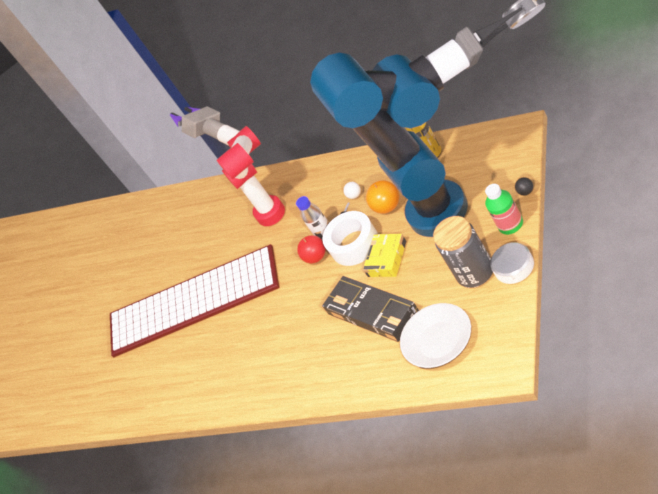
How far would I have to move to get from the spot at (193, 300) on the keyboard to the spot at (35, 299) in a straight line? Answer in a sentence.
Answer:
It's about 0.5m.
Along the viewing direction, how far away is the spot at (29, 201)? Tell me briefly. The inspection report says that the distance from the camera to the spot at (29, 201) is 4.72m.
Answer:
4.72m.
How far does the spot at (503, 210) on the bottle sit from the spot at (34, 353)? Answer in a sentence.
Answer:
I get 1.22m.
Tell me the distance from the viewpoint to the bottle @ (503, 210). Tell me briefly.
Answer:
2.66m from the camera.
